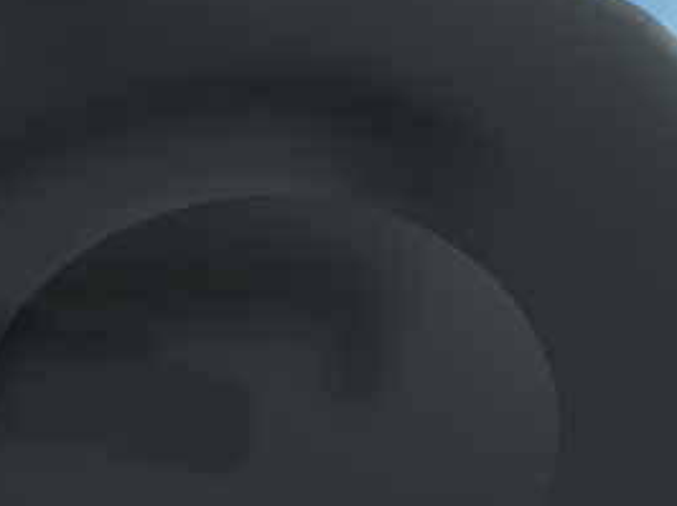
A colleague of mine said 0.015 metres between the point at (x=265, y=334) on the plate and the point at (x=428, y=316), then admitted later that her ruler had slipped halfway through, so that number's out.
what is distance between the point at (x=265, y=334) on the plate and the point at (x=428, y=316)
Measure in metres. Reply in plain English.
0.031 metres or so.

